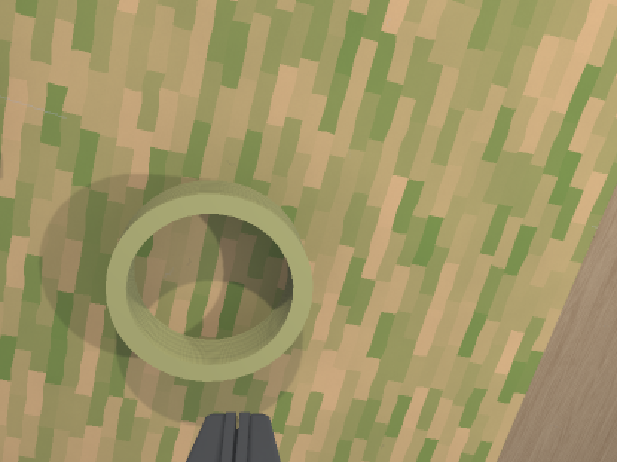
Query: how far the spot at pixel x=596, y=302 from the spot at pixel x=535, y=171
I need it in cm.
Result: approx 124.4 cm
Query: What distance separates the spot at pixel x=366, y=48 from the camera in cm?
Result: Depth: 25.4 cm.
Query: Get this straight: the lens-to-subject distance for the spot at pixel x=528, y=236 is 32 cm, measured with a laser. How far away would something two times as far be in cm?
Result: Going by the figure you gave, it's 64 cm.
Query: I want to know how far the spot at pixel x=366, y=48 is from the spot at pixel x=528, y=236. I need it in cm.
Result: I get 13.8 cm.
